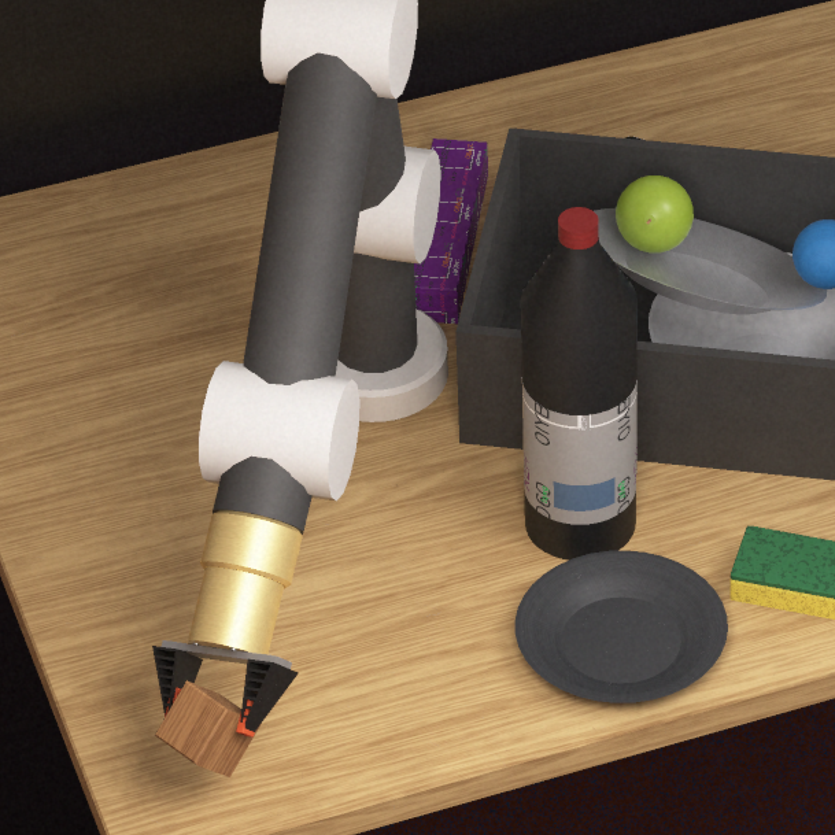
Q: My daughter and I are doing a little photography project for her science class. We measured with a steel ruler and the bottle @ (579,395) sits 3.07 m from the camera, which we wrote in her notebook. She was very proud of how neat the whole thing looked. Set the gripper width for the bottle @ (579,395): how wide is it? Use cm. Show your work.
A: Depth ≈ 307.0 cm (as stated)
Edge pixels: (523, 383), (636, 383)
Span in pixels = 636 − 523 = 113 px
Focal length ≈ 4050 px
Physical span = depth × span in pixels / focal length = 307.0 × 113 / 4050 = 8.6 cm
